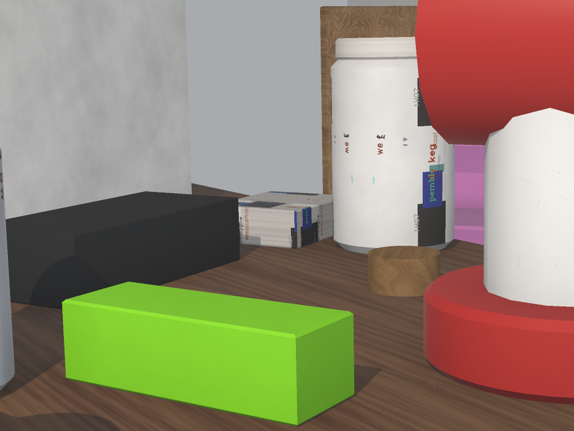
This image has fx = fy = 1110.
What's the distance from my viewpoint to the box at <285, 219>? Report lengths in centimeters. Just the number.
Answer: 81
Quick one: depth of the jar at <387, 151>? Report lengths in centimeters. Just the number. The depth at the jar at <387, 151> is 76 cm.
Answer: 76
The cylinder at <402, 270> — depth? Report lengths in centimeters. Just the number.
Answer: 65
